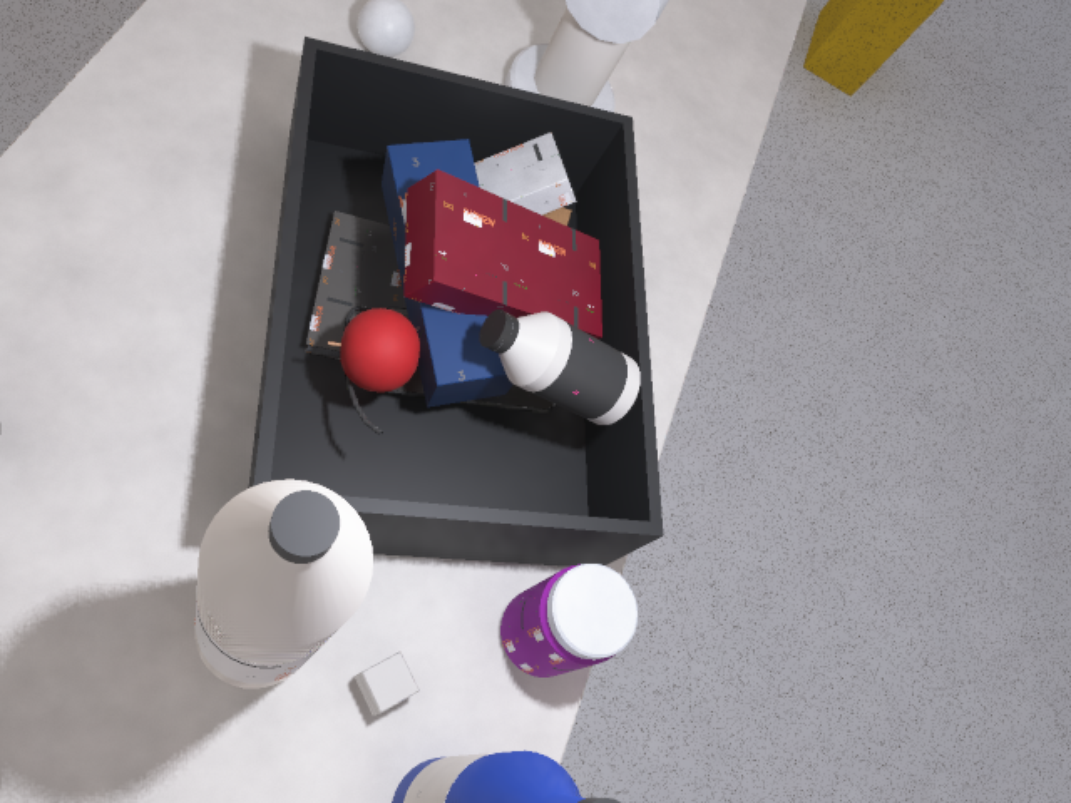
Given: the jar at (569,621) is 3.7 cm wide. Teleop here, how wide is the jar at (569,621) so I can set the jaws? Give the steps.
True size ≈ 3.7 cm, as given
Answer: 3.7 cm
